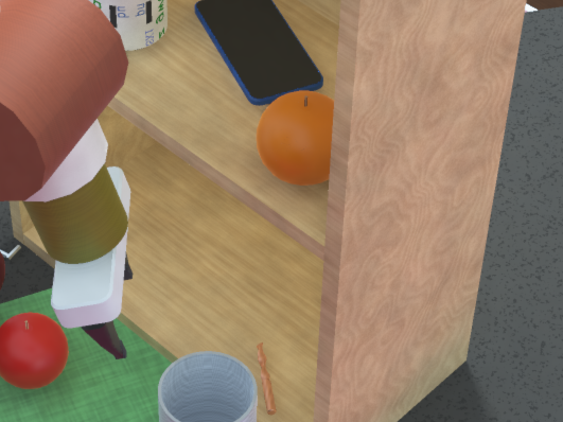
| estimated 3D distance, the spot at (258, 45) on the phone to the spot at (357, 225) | 9.9 inches |
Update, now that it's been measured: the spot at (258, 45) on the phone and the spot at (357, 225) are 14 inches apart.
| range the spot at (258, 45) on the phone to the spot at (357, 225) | 14 inches |
